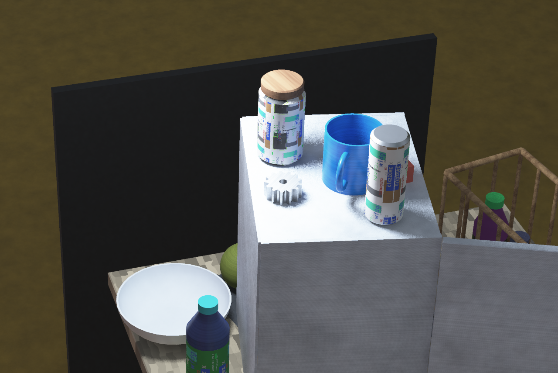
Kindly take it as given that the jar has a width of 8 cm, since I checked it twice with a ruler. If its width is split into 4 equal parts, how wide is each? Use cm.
It works out to 2 cm.
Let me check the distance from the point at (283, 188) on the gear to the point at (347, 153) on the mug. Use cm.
It comes to 12 cm.
